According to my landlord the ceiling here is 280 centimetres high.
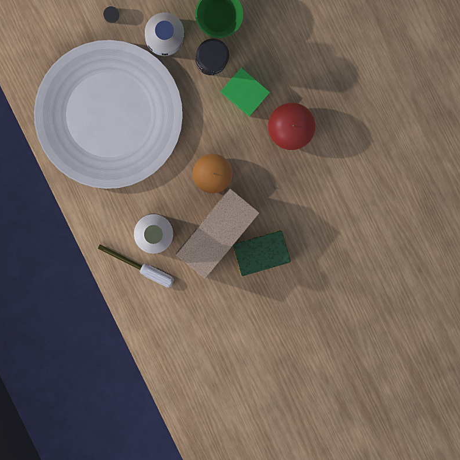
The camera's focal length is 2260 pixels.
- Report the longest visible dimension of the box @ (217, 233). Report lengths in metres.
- 0.14 m
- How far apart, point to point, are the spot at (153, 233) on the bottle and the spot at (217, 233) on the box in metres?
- 0.13 m
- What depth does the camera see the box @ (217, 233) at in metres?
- 3.7 m
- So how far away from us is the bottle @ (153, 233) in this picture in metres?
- 3.61 m
